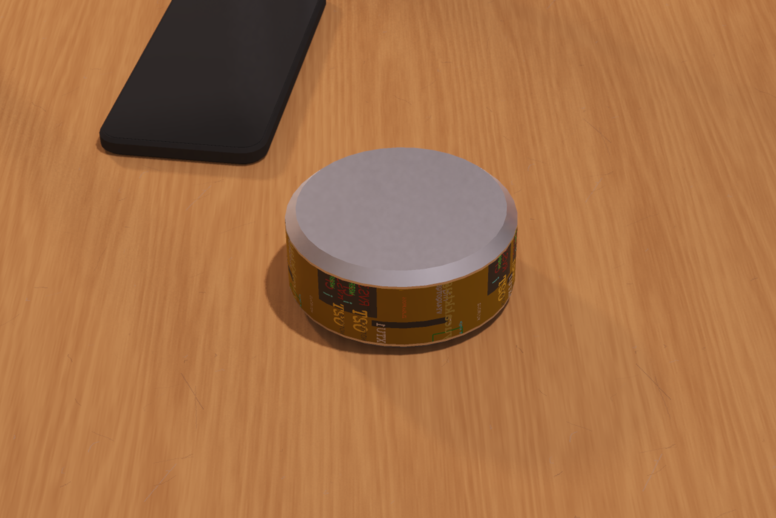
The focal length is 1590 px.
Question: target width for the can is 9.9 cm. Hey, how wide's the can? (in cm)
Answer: Probably around 8.2 cm.

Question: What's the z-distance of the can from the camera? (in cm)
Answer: I'd say 56 cm.

